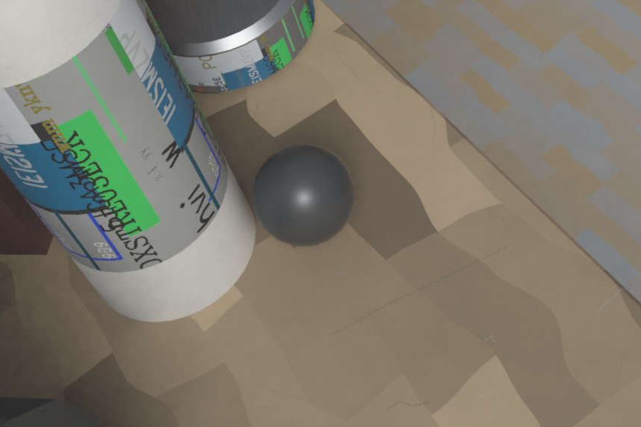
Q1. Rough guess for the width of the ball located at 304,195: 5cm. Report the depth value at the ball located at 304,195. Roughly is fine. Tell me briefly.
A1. Relative to the camera, the ball located at 304,195 sits at a depth of 43cm.

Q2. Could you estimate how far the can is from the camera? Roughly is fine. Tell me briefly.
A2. The z-distance from the camera to the can is 51cm.

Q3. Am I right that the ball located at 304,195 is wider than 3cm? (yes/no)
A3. yes

